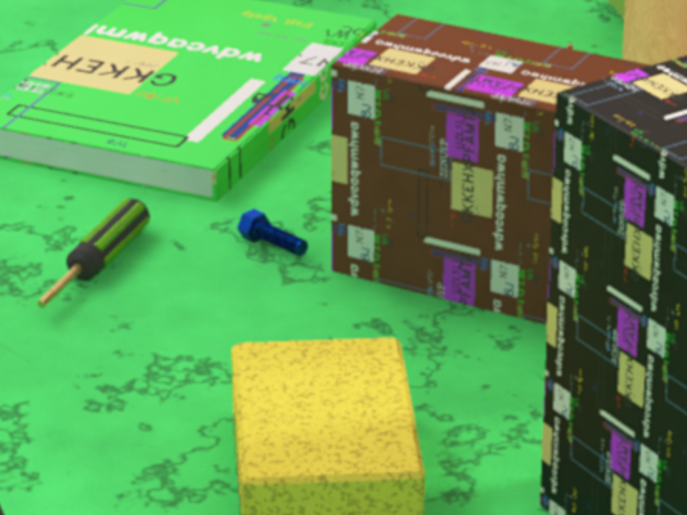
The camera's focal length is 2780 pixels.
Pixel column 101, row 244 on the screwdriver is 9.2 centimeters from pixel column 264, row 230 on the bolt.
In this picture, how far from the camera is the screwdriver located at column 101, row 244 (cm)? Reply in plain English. The depth of the screwdriver located at column 101, row 244 is 148.4 centimetres.
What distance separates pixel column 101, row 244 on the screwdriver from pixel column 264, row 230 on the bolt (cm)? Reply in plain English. Going straight from pixel column 101, row 244 on the screwdriver to pixel column 264, row 230 on the bolt covers 9.2 centimetres.
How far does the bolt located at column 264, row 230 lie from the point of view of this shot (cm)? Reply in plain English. Along the camera's viewing axis, the bolt located at column 264, row 230 is 151.5 centimetres out.
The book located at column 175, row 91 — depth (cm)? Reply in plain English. Seen from the camera, the book located at column 175, row 91 lies at a depth of 165.2 centimetres.
